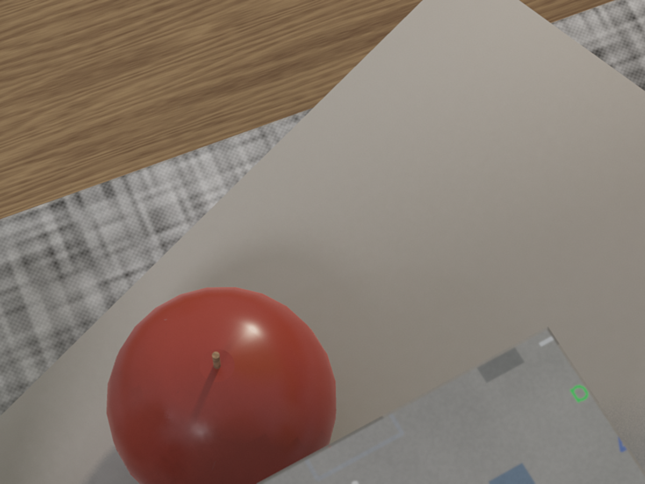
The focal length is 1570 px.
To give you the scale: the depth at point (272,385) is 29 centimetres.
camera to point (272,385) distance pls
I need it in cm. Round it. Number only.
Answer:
29
